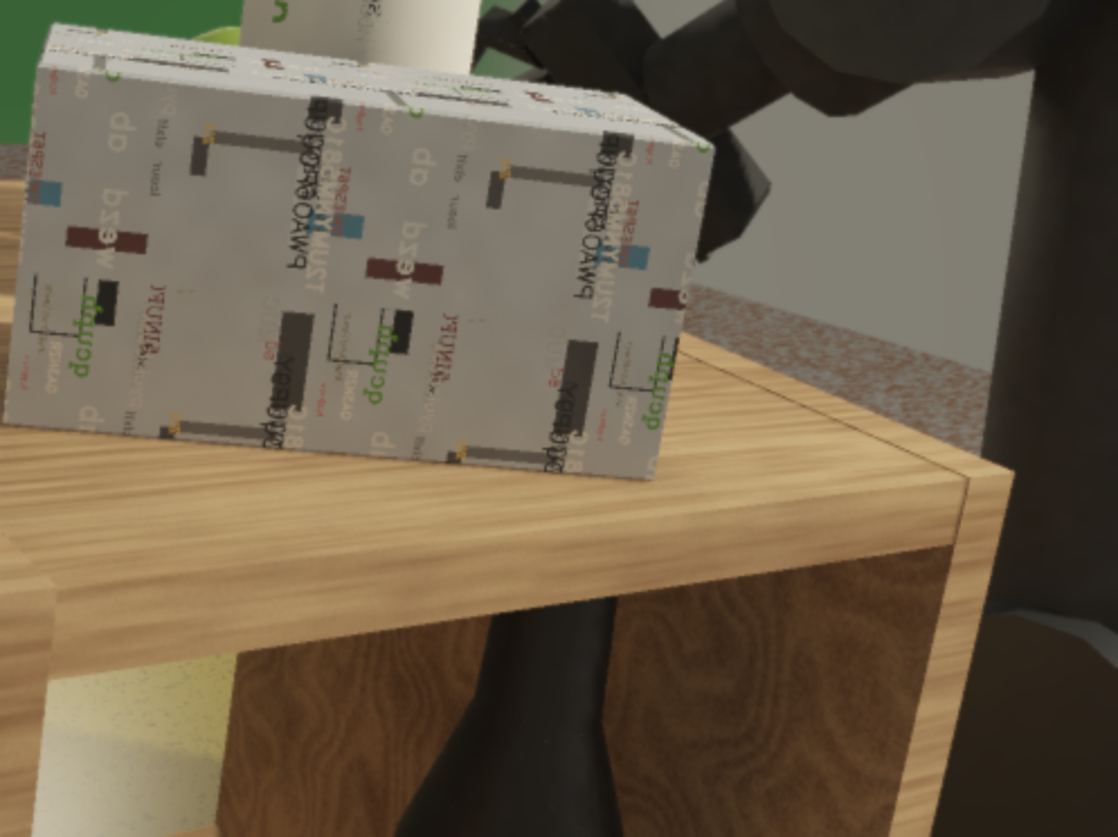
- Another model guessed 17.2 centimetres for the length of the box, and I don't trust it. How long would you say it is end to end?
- approximately 13.4 centimetres
